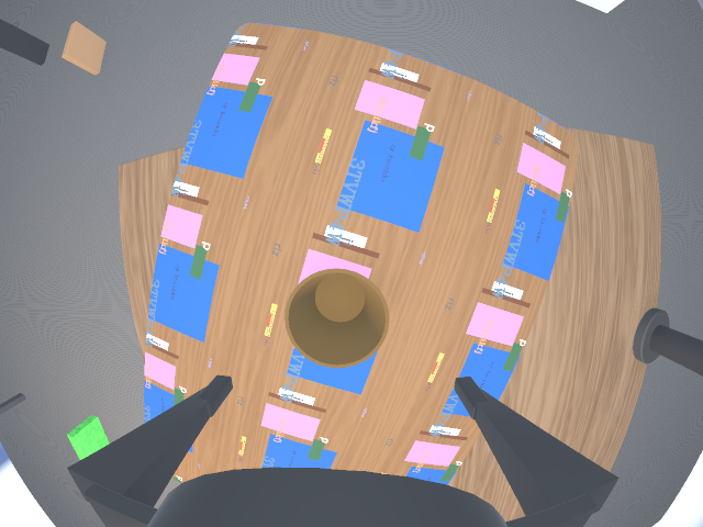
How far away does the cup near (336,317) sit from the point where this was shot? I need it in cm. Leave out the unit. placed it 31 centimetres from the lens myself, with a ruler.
31
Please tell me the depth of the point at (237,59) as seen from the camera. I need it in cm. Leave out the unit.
28
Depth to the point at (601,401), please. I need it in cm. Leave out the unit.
33.5
